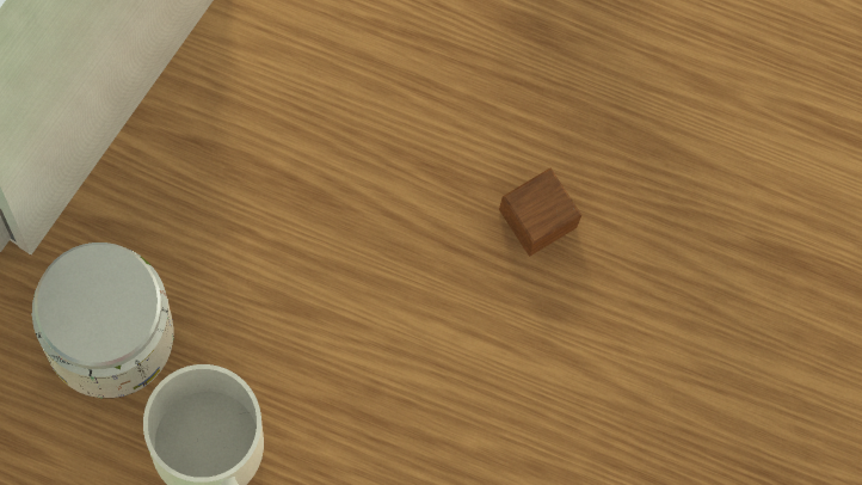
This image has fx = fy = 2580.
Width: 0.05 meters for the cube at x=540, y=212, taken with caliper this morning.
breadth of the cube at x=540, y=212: 0.05 meters
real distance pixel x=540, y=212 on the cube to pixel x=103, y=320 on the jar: 0.35 meters
